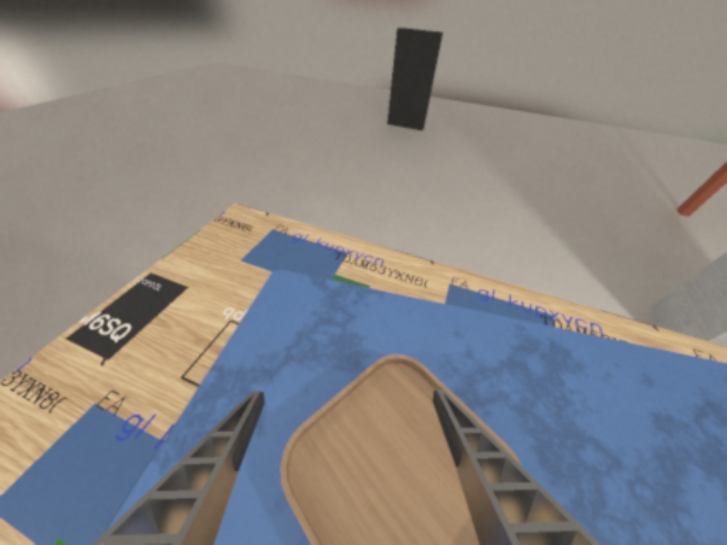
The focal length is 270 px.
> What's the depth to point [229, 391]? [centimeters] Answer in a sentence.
It's about 20.7 cm away.
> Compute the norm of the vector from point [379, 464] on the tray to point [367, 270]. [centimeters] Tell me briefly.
Just about 17.8 cm.
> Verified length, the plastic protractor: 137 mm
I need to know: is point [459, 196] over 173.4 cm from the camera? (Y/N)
Y
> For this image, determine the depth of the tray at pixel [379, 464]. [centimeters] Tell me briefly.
17.8 cm.
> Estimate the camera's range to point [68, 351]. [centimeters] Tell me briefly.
About 22.3 cm from the camera.
